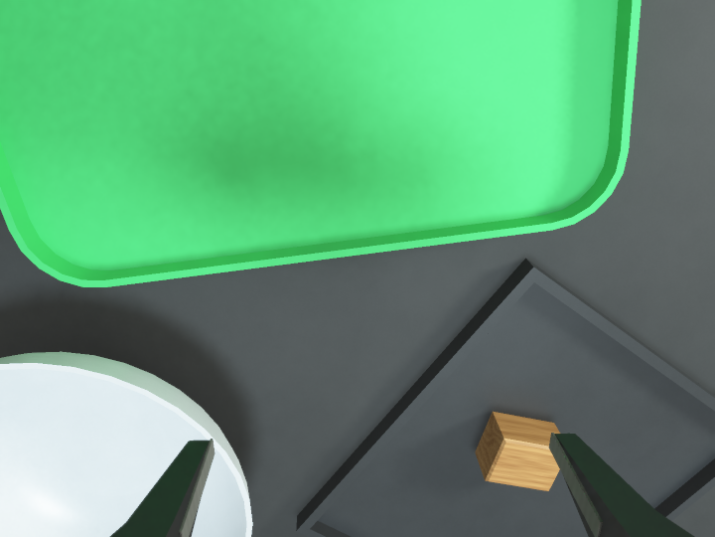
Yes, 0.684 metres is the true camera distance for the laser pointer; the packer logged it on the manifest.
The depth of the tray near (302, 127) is 0.257 metres.
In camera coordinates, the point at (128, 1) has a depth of 0.232 metres.
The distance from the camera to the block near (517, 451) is 0.308 metres.
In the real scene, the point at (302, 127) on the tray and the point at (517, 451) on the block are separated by 0.216 metres, point to point.
